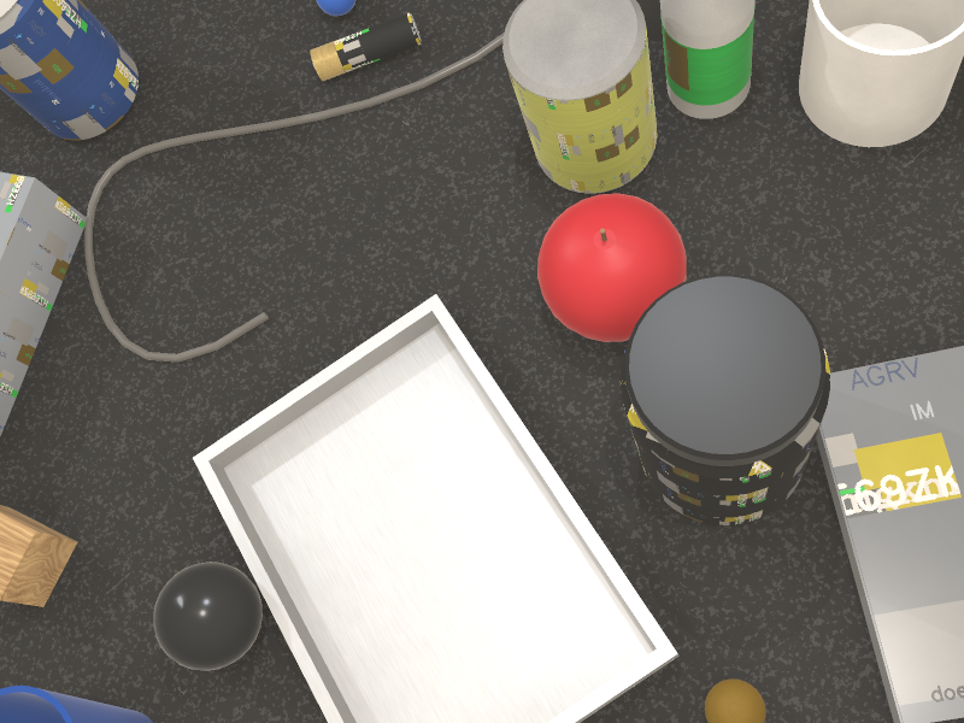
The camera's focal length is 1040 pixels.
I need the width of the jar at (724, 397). 8.5 cm.
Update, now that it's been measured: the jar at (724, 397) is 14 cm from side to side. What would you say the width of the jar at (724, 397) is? 14 cm.
